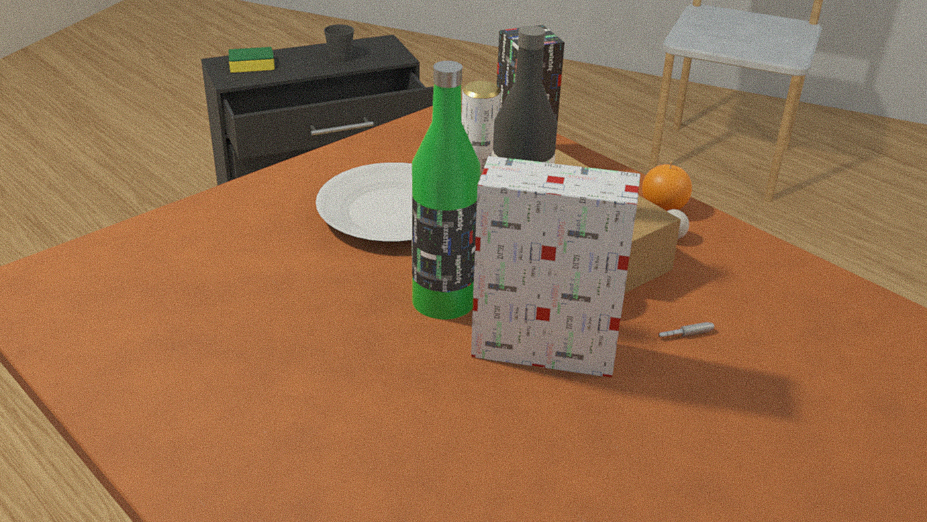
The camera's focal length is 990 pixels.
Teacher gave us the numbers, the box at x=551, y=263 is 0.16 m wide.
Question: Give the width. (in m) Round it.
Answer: 0.16 m.

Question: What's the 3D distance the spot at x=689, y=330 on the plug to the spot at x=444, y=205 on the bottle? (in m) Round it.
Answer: Approx. 0.33 m.

